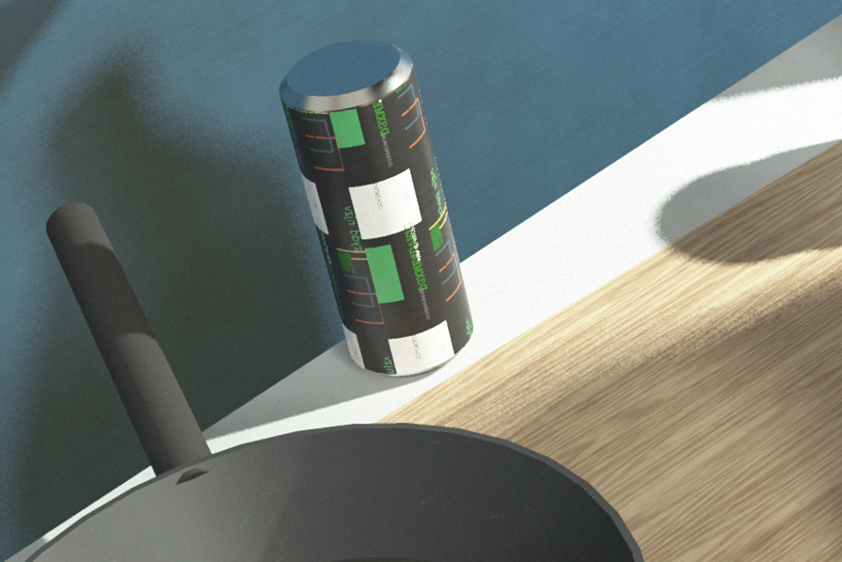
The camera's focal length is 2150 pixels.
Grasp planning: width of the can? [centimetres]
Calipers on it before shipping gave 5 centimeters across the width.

5 centimeters

